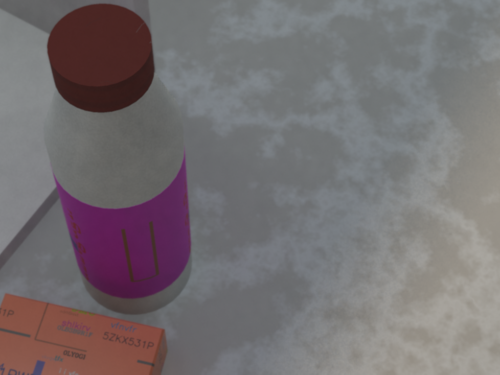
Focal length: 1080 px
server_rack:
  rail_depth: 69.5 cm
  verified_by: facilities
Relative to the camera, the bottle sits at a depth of 32.7 cm.
